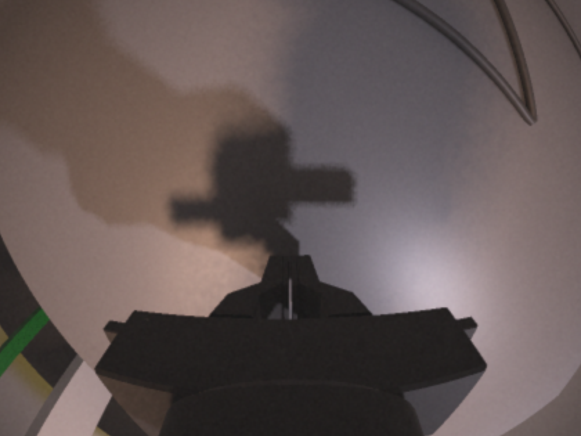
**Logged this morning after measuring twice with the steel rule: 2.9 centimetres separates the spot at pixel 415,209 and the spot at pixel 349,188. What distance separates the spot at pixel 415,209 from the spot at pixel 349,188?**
2.9 centimetres

